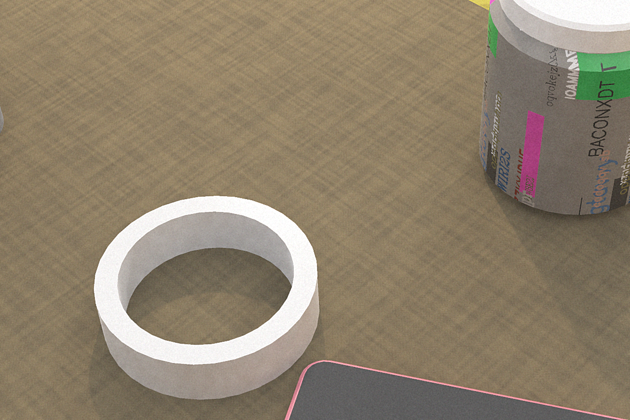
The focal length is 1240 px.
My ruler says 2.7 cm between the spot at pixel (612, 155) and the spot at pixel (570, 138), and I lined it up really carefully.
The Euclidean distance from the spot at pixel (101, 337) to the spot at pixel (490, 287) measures 21 cm.
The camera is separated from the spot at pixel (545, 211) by 70.6 cm.
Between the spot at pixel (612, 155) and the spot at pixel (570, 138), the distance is 2.7 cm.
